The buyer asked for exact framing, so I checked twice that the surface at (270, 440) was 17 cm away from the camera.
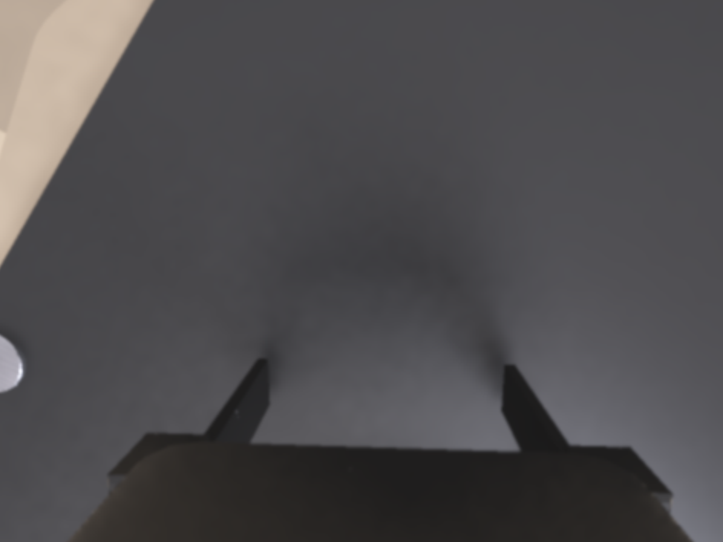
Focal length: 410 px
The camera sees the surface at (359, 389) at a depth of 16 cm.
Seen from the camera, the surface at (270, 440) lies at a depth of 17 cm.
